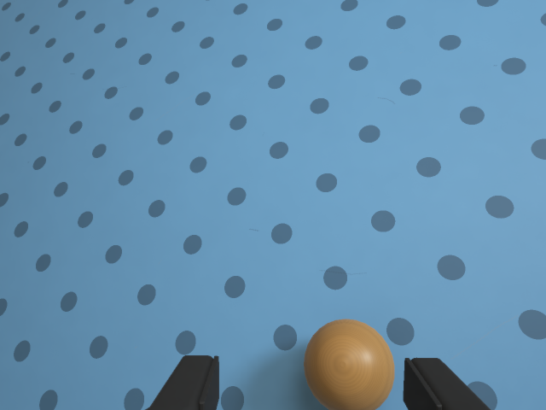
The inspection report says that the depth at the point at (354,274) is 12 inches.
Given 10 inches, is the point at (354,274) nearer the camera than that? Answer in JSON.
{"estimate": false}
